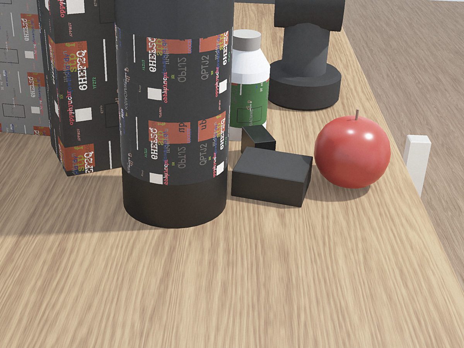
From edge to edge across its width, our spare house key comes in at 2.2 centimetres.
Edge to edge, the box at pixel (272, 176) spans 6.8 centimetres.
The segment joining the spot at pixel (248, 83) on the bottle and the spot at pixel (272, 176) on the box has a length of 12.7 centimetres.
